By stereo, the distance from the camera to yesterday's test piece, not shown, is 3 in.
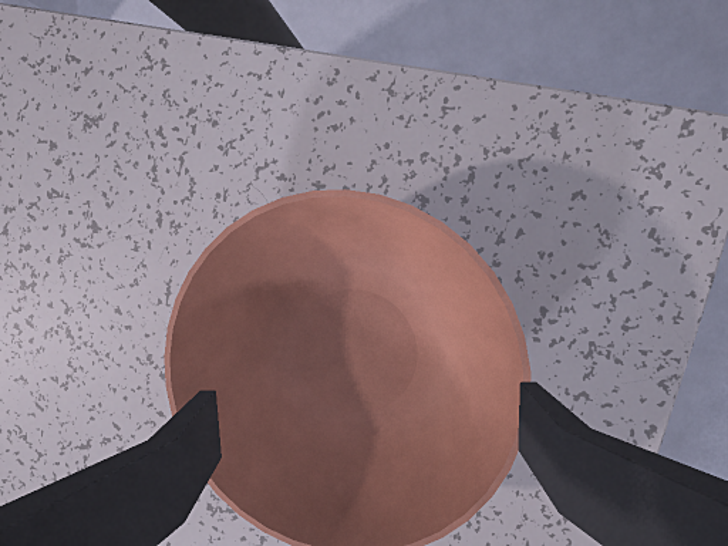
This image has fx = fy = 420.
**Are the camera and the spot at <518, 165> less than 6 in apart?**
nope

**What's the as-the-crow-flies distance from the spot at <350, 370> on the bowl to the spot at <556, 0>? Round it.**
That's roughly 46 in.

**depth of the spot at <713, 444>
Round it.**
Maybe 41 in.

